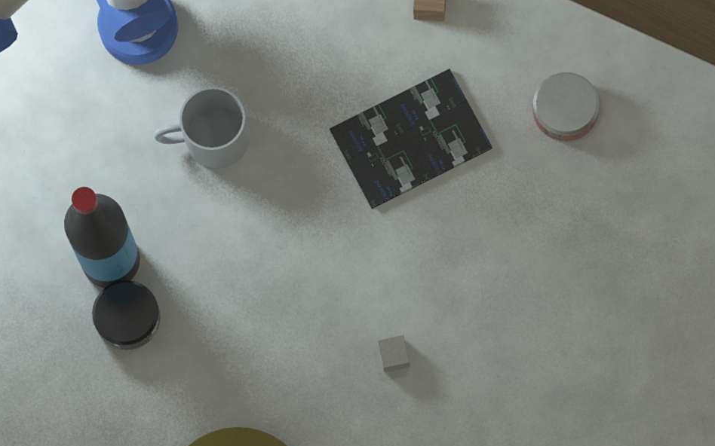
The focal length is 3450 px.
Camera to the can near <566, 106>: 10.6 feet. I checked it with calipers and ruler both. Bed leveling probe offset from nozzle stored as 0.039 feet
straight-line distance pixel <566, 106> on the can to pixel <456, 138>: 0.4 feet.
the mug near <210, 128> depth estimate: 10.7 feet.
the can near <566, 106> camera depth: 10.6 feet.
